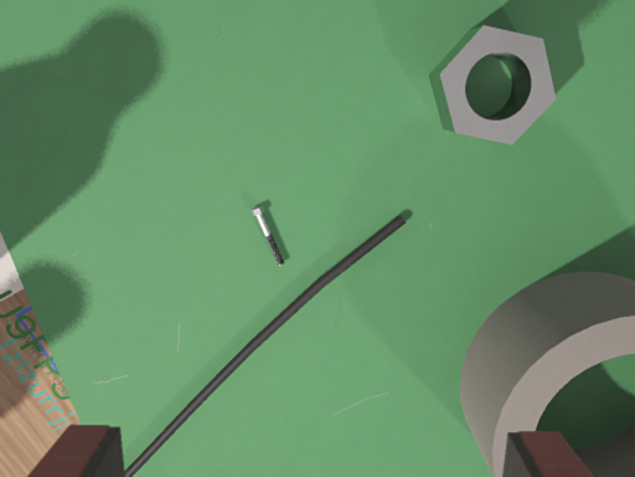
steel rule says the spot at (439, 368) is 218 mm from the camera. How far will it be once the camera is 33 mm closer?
185 mm.
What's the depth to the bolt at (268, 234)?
200 mm.
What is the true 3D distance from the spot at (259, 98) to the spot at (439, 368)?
123 mm.
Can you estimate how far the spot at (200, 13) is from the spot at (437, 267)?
121 mm.
